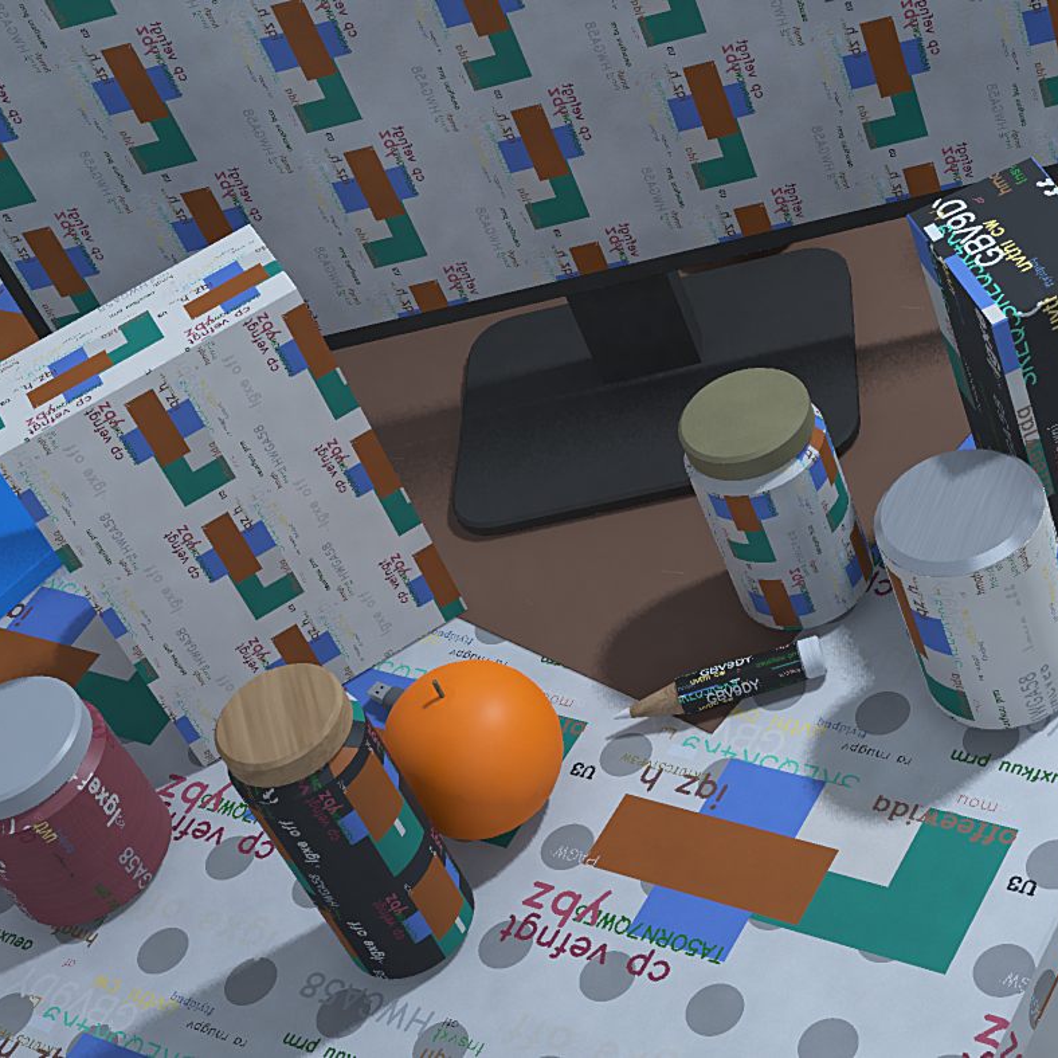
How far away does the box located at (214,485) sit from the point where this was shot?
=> 1111 mm
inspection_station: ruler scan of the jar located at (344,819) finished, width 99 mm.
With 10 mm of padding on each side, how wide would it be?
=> 119 mm
